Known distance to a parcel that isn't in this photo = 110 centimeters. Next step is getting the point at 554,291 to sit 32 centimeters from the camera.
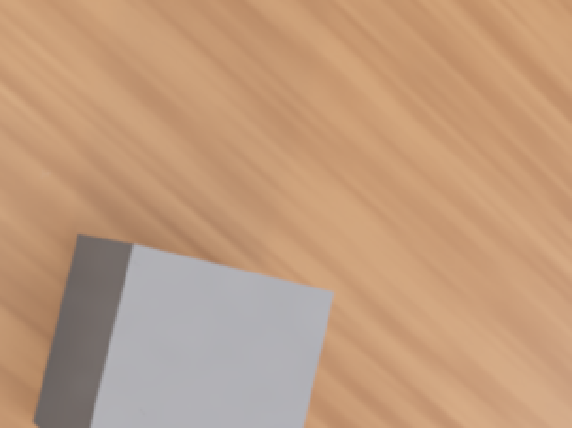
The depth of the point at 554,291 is 36 centimeters.
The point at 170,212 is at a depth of 31 centimeters.
